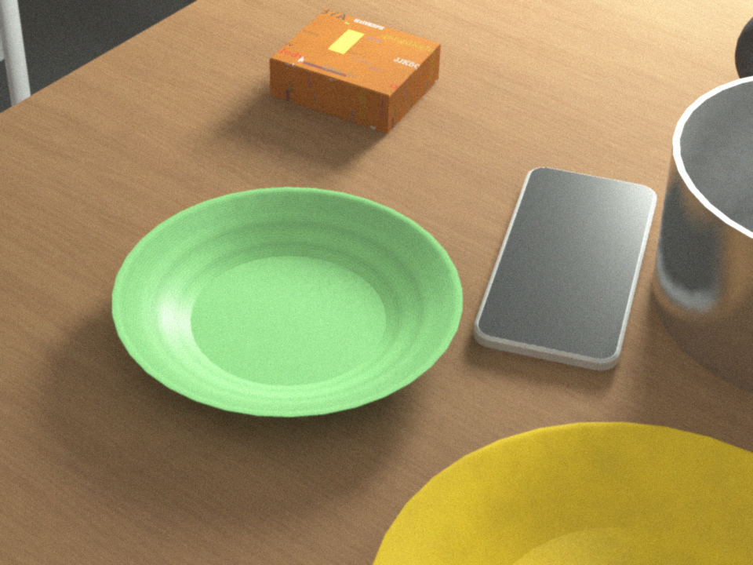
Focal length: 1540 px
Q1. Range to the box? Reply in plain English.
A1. Looks like 96 centimeters.

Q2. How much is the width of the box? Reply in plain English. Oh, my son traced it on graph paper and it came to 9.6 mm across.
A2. 9.6 mm can't be right. It looks like about 9.6 centimeters.

